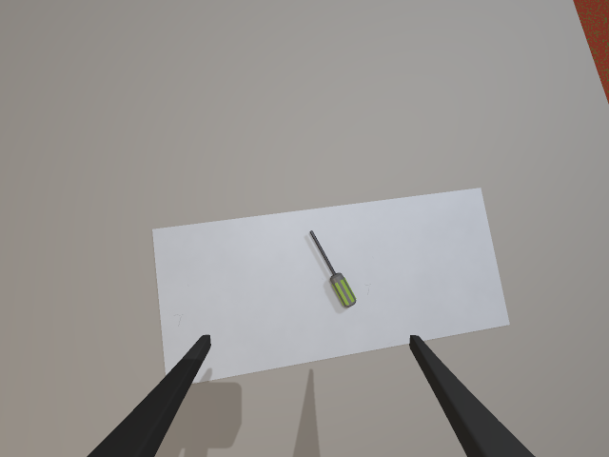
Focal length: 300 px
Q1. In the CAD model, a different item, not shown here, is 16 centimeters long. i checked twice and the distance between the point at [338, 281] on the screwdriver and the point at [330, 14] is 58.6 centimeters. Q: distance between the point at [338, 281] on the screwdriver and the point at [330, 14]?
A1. 58.6 centimeters

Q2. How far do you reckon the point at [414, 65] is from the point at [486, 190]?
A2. approximately 32.3 centimeters

